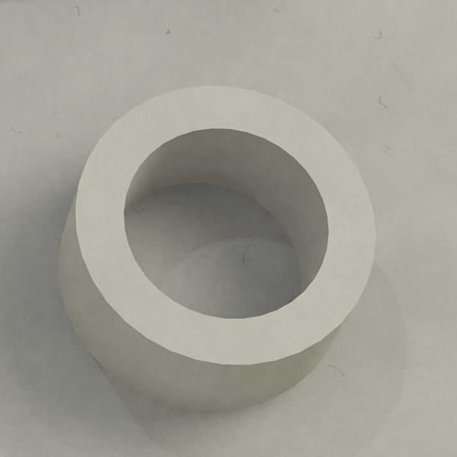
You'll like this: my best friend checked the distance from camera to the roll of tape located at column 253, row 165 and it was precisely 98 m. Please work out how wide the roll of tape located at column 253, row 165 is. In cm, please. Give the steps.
98 m can't be right, so I'll go by the picture.
Depth ≈ 98.4 cm
Endpoints: (73, 199), (358, 298)
Apparent size = √((358 - 73)² + (298 - 199)²) = 302 px
Focal length ≈ 2720 px
Physical size = depth × apparent size / focal length = 98.4 × 302 / 2720 = 10.9 cm
